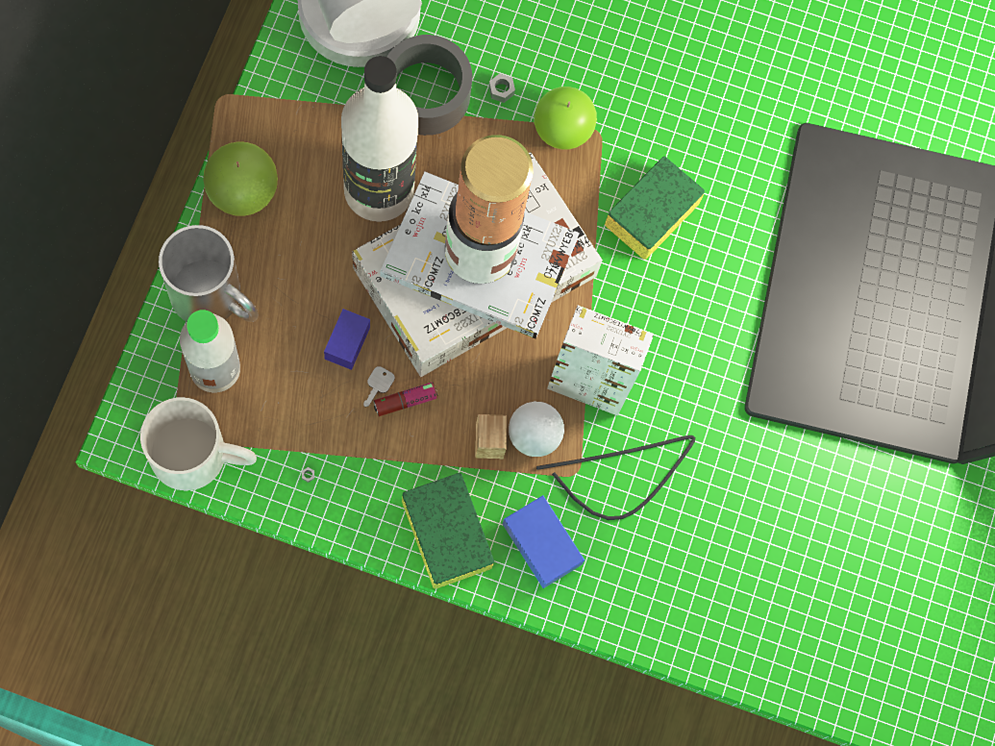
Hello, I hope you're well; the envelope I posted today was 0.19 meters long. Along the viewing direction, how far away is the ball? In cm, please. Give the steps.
Actual size ≈ 5.5 cm
Edges: (509, 429), (563, 429)
Size in pixels = 563 - 509 = 54 px
Focal length ≈ 1870 px
Depth = focal length * actual size / size in pixels = 1870 * 5.5 / 54 = 190.5 cm
